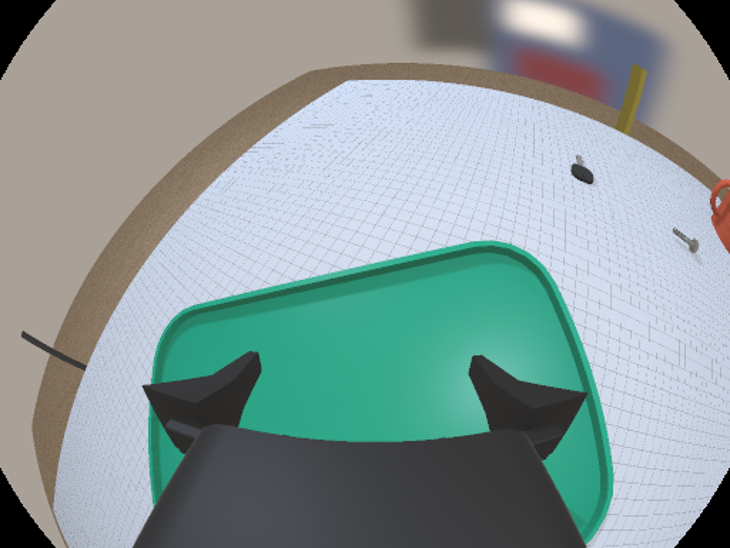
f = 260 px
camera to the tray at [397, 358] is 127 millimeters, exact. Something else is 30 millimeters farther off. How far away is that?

That would be 157 millimeters.

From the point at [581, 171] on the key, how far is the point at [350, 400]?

278 millimeters

